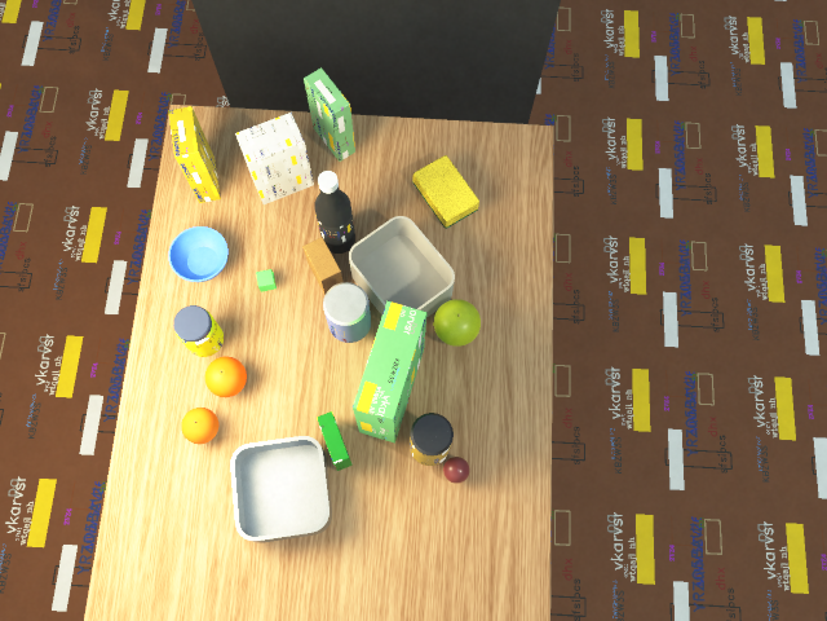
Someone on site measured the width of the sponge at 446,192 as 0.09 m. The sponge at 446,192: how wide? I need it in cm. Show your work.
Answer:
Actual size = 9.0 cm (from the question)
No estimate is needed, so the answer is 9.0 cm.
